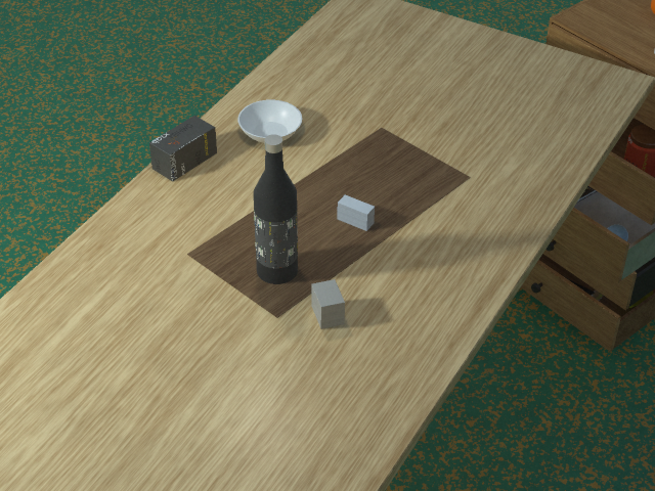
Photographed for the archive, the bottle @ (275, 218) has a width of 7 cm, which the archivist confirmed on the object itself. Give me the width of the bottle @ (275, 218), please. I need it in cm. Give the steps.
Real size: about 7.0 cm, as given
No estimate is needed, so the answer is 7.0 cm.
